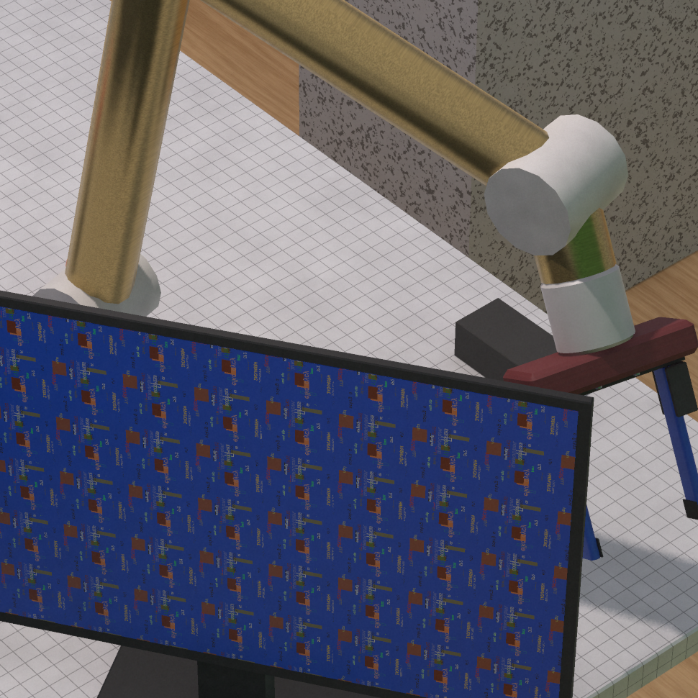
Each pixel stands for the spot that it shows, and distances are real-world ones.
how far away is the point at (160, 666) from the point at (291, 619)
about 0.2 metres
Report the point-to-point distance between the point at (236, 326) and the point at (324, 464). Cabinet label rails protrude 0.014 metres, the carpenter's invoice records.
about 0.6 metres
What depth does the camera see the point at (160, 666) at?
about 2.6 metres
